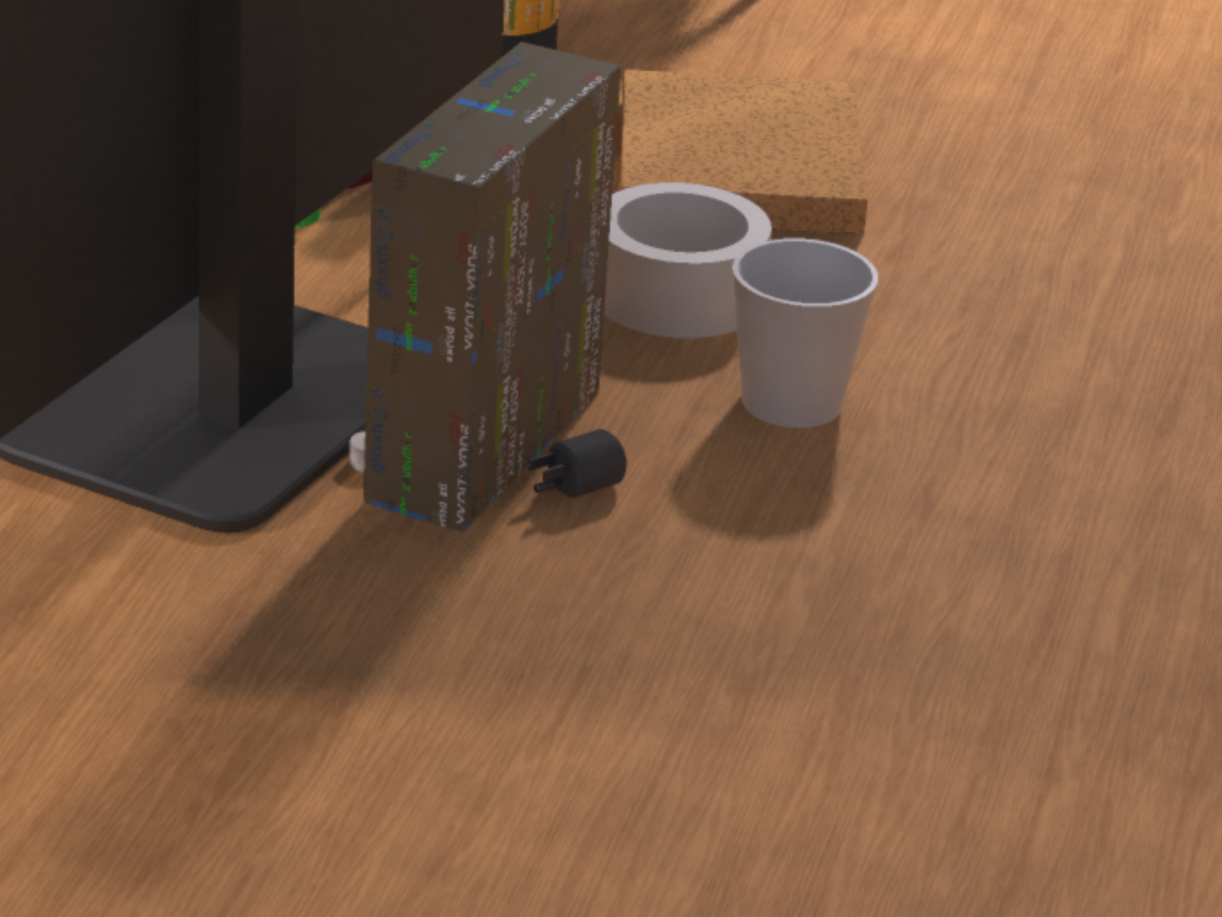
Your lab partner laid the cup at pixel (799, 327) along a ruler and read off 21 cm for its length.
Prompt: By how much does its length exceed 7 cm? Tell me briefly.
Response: That comes to 14 cm.

